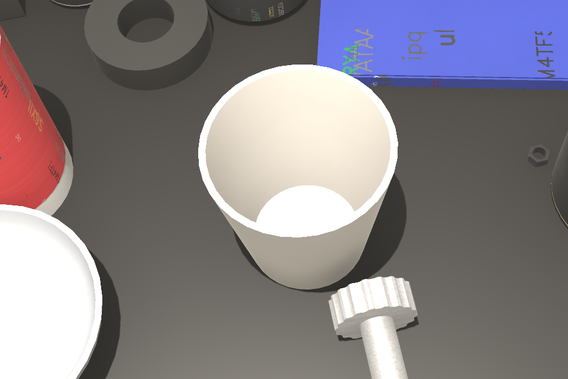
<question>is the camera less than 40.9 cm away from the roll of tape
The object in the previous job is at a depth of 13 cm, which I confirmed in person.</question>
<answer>no</answer>
